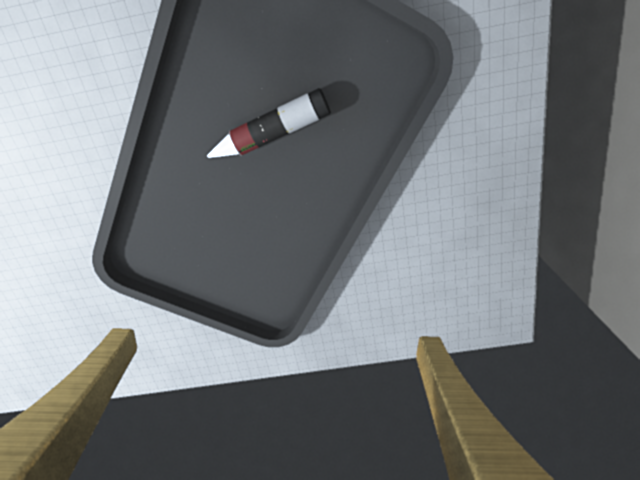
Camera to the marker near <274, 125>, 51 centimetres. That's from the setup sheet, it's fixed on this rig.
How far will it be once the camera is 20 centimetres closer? It works out to 31 centimetres.
